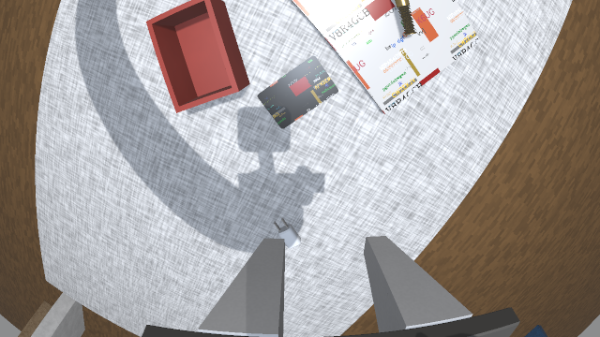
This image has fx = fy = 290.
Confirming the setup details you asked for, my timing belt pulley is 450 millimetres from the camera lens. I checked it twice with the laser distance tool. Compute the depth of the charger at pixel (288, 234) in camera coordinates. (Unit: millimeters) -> 408
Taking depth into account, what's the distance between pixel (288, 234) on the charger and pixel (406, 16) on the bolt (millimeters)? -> 320
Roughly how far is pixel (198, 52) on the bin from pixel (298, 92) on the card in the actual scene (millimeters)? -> 134
